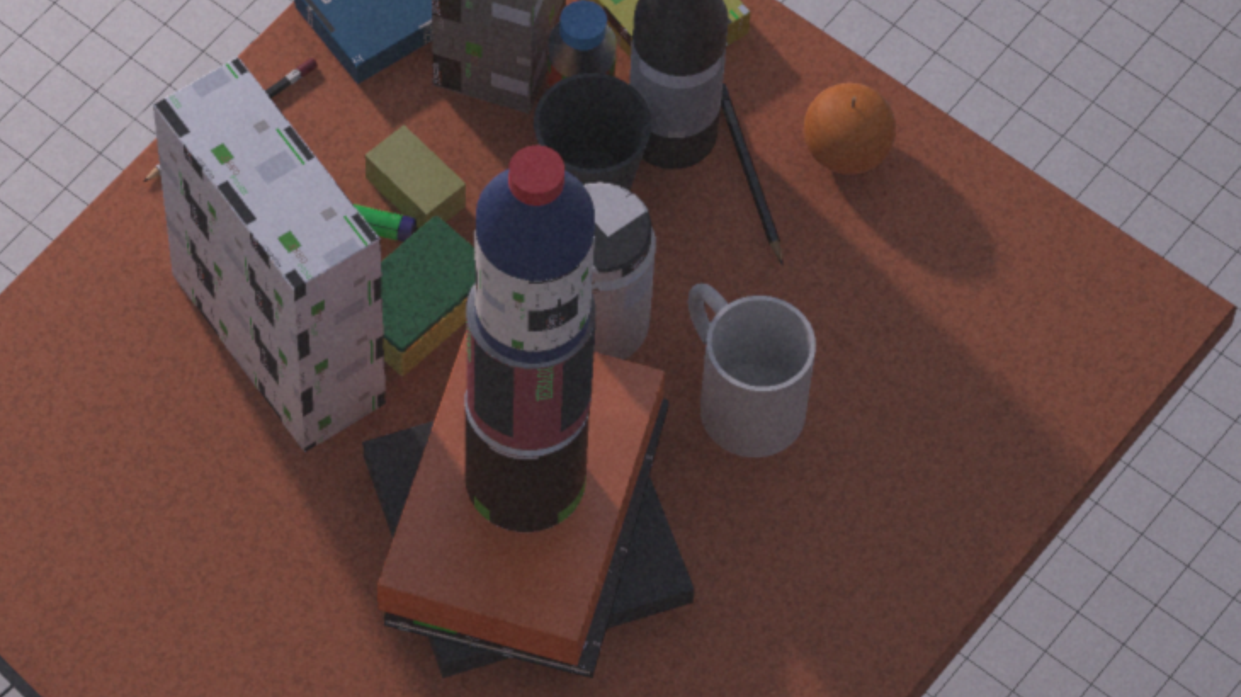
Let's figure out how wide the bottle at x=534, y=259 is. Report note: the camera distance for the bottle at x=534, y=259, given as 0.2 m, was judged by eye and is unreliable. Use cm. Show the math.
Depth ≈ 237.9 cm
Edges: (476, 255), (592, 255)
Span in the image = 592 − 476 = 116 px
Focal length ≈ 4350 px
Real span = depth × span in the image / focal length = 237.9 × 116 / 4350 = 6.3 cm
